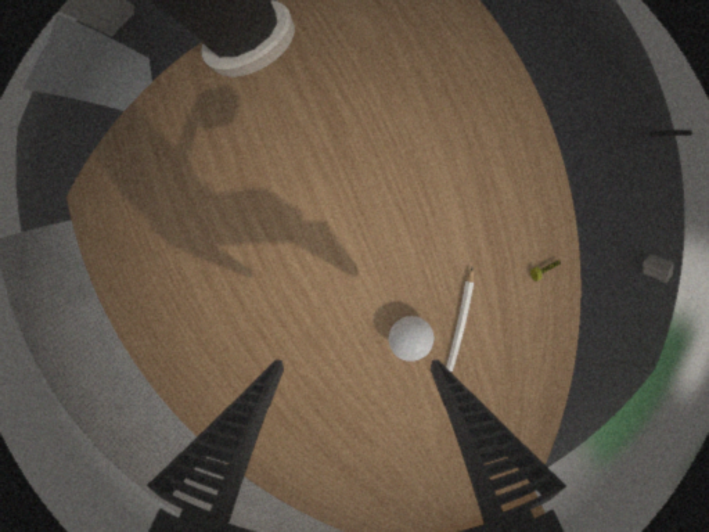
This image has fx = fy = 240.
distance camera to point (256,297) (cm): 21.3
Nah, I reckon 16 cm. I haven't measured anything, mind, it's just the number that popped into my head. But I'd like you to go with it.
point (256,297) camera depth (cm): 21.3
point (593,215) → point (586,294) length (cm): 57.7
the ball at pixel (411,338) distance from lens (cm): 18.4
